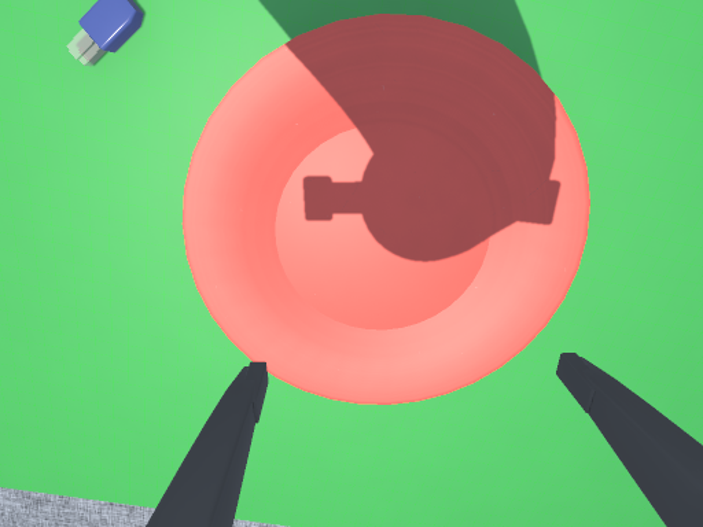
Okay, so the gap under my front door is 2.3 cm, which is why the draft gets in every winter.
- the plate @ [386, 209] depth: 24.9 cm
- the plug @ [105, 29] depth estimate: 20.3 cm
